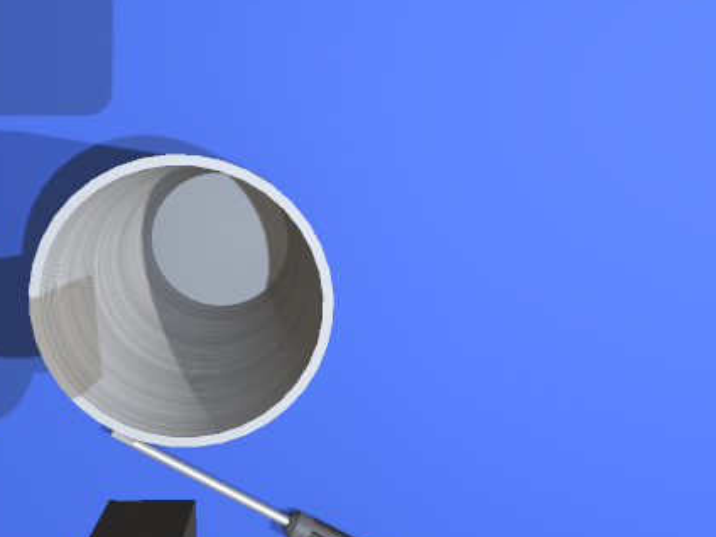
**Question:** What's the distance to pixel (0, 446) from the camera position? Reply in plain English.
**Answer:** Looks like 36.1 centimeters.

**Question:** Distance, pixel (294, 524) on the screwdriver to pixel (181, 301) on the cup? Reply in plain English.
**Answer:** Estimated: 10.7 centimeters.

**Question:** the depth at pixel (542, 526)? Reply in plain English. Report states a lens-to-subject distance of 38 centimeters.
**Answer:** The depth is 38 centimeters.

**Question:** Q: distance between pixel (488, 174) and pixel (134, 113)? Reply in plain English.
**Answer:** 14.4 centimeters

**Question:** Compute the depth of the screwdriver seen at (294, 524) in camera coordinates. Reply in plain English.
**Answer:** Depth: 36.1 centimeters.

